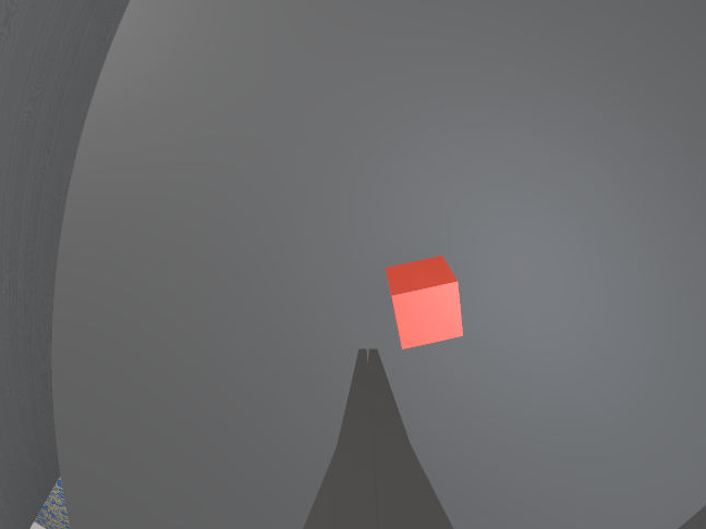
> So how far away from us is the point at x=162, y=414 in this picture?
I'd estimate 0.255 metres.
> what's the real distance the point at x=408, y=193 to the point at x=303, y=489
The distance is about 0.264 metres.
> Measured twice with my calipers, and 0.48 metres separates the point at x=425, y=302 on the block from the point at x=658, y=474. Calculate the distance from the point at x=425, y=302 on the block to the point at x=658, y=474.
It's 0.48 metres, as stated.
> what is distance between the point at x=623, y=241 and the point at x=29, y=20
It comes to 0.652 metres.
